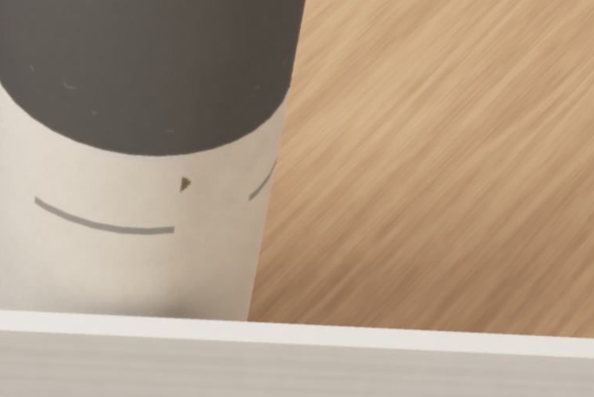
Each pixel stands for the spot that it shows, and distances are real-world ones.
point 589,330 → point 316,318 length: 68mm.
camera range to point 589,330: 585mm.
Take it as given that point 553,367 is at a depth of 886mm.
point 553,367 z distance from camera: 886mm.
